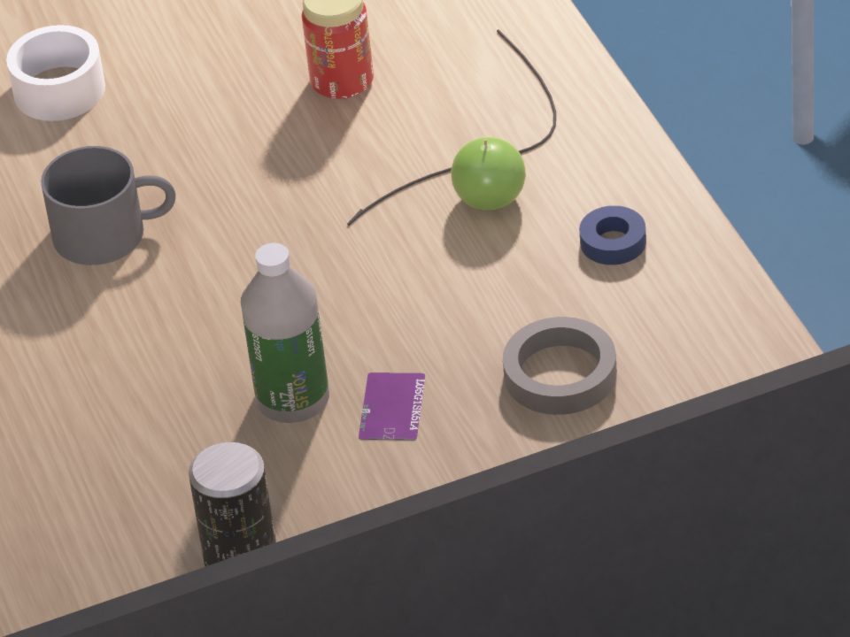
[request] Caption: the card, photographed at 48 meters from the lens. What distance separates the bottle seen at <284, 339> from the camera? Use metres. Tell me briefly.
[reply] 3.24 meters or so.
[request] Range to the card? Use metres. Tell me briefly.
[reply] That 48 meters doesn't fit this picture. I'd estimate 3.32 meters.
